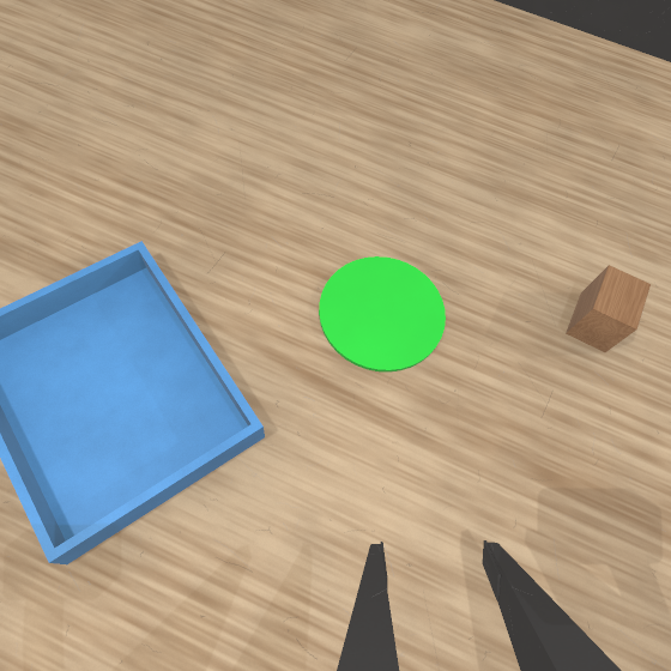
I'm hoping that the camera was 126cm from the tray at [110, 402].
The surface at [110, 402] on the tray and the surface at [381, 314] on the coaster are 19cm apart.
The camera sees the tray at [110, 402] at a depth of 35cm.
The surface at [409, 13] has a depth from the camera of 54cm.
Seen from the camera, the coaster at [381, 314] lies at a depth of 39cm.
